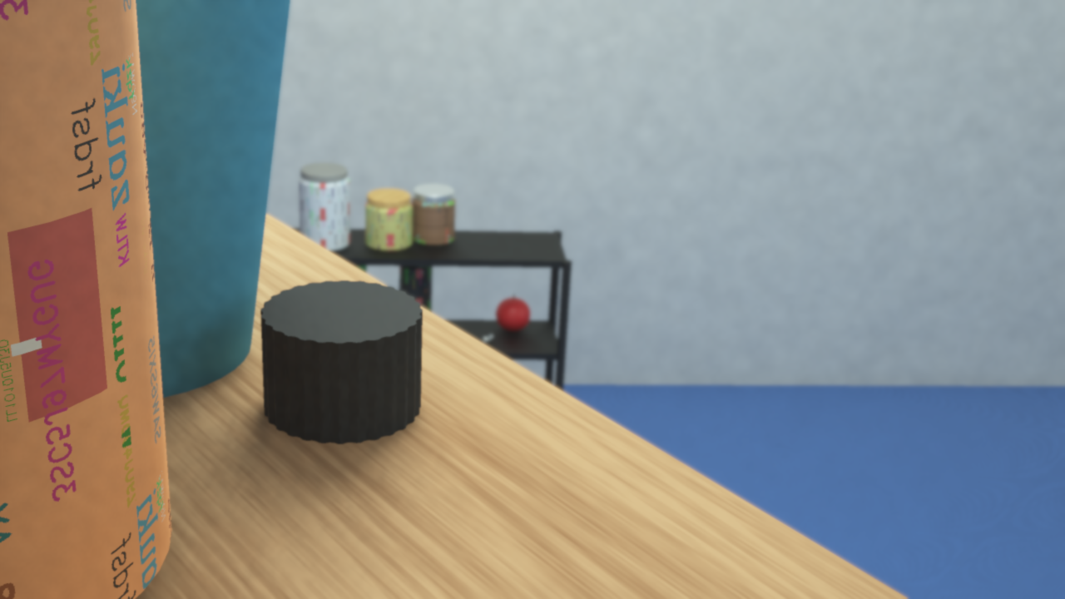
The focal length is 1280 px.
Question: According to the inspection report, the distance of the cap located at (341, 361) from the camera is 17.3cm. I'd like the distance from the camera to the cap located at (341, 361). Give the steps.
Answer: Distance = 17.3 cm (as stated)
So the depth is 17.3 cm.
